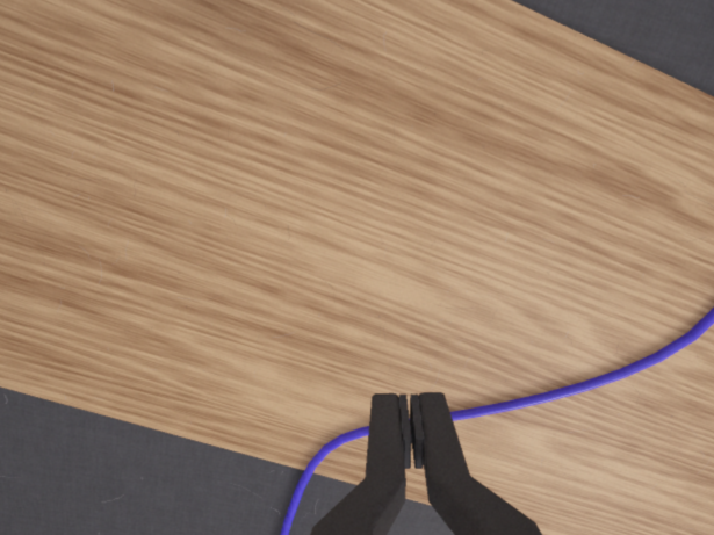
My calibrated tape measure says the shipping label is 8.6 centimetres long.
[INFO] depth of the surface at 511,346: 23 centimetres.
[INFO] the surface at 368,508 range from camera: 10.1 centimetres.
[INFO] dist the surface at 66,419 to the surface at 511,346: 22.5 centimetres.
